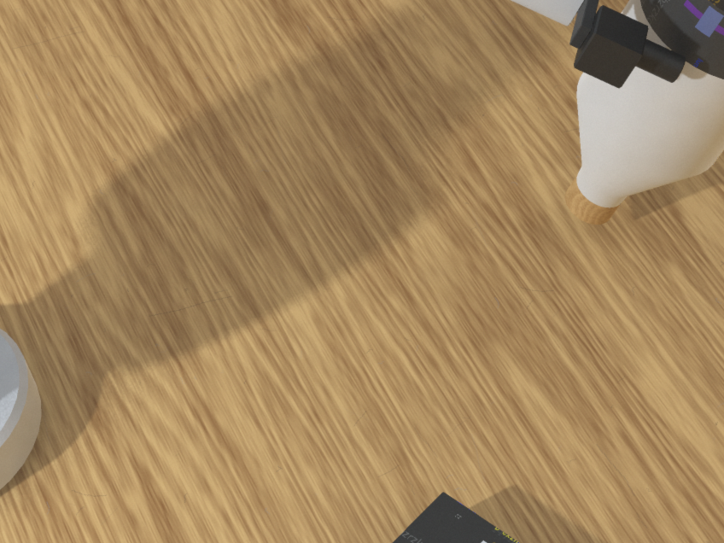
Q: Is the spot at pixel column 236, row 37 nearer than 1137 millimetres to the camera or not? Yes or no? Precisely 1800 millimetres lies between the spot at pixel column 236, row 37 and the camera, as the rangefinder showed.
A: no
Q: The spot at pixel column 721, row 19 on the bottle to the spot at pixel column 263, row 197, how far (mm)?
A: It comes to 467 millimetres.
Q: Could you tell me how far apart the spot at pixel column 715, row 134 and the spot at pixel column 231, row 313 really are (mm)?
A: Straight line: 409 millimetres.
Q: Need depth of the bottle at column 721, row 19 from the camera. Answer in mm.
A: 1343 millimetres.
